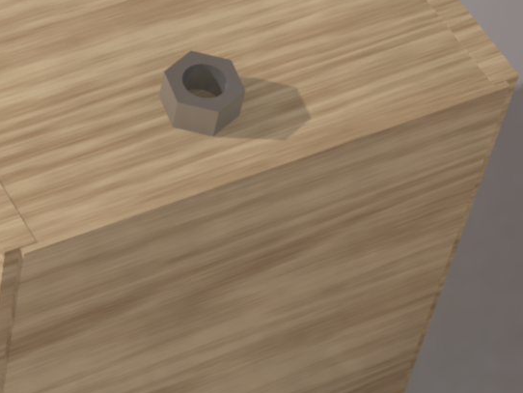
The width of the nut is 3.7 cm.
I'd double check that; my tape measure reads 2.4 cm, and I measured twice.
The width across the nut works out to 2.4 cm.
